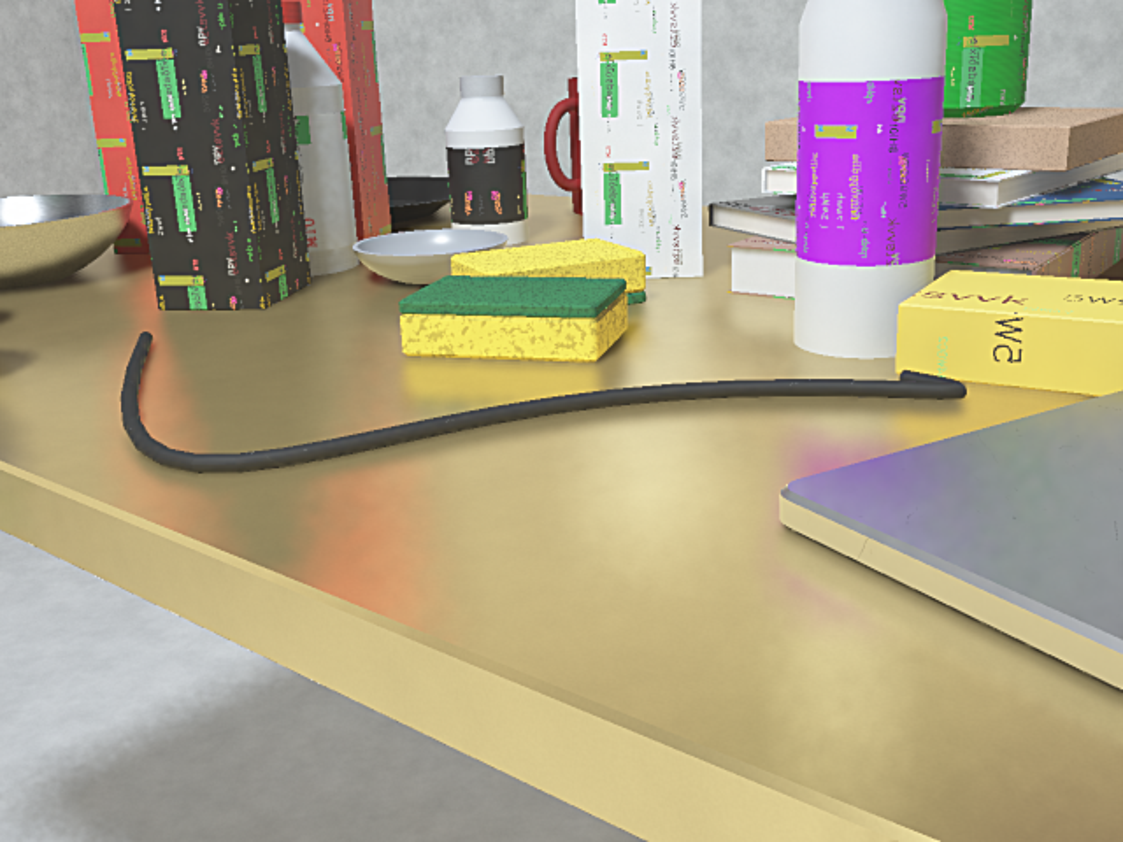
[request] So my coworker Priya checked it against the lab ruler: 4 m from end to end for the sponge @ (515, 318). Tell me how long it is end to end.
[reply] 4 m can't be right. It looks like about 4 inches.
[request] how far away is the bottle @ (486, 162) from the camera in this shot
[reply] 32 inches.
